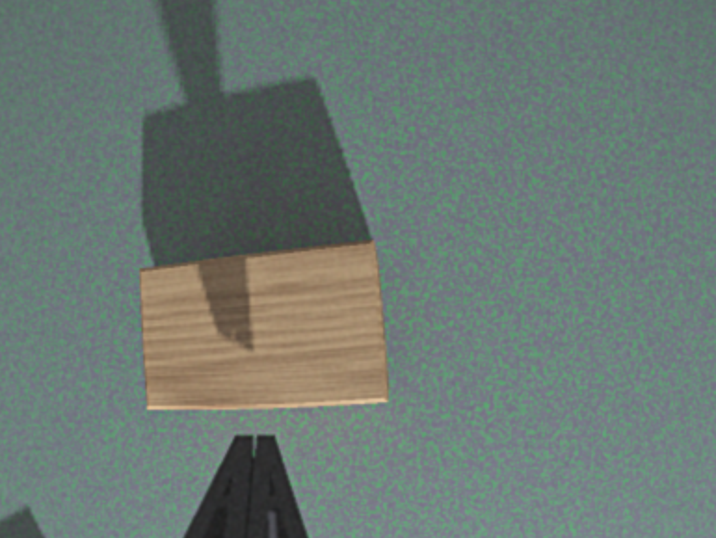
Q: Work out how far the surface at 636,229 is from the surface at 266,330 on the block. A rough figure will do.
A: 14 cm
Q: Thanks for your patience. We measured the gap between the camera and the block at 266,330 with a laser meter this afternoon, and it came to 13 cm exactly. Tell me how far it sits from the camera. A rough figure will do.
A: 13 cm
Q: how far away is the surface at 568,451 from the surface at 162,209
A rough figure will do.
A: 19 cm
